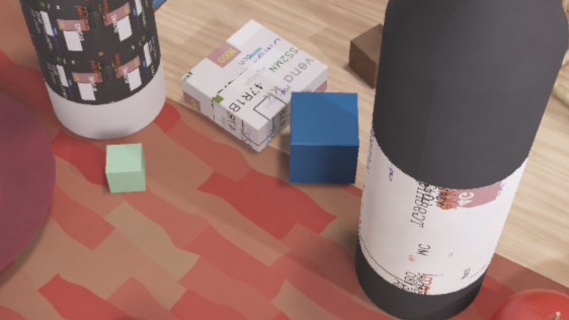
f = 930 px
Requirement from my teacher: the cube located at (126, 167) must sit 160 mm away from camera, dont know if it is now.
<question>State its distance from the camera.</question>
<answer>656 mm</answer>
